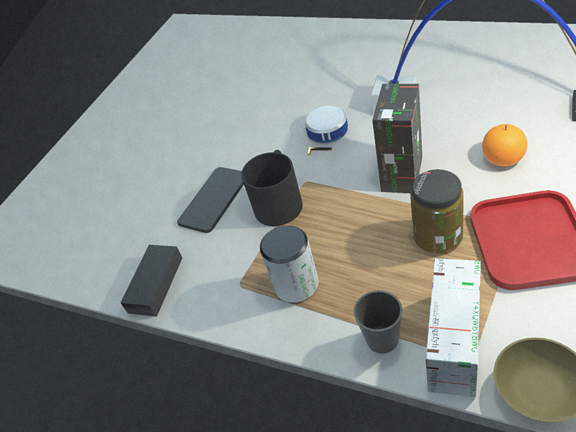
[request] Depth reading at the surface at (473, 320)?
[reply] ~78cm
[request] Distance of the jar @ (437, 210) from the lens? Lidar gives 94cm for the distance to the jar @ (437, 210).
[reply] 94cm
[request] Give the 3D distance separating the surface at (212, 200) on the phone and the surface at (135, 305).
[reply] ~27.4cm
